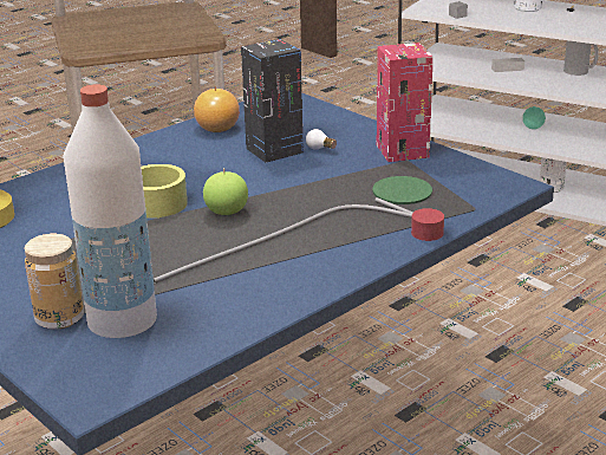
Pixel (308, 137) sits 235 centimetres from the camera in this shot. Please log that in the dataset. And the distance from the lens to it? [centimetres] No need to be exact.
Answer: 235 centimetres
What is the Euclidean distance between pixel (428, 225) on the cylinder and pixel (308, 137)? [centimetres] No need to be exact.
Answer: Approximately 49 centimetres
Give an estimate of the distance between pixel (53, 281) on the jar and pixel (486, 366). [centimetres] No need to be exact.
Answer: Approximately 161 centimetres
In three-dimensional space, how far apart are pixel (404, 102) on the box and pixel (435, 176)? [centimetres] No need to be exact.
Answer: Approximately 18 centimetres
